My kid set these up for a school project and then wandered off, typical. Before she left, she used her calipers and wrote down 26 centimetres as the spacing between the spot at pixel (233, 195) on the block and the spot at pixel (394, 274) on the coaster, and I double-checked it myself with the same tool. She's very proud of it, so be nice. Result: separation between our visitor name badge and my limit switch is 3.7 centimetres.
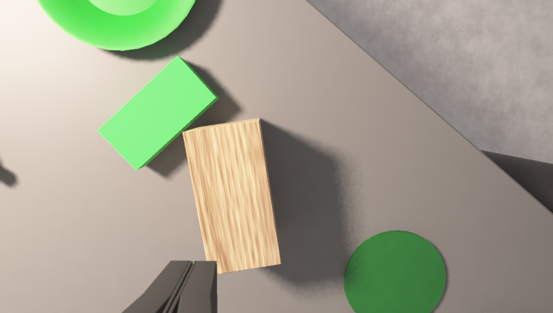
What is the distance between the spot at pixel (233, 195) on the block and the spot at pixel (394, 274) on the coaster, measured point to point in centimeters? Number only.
26

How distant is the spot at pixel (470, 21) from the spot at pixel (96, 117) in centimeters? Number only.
175

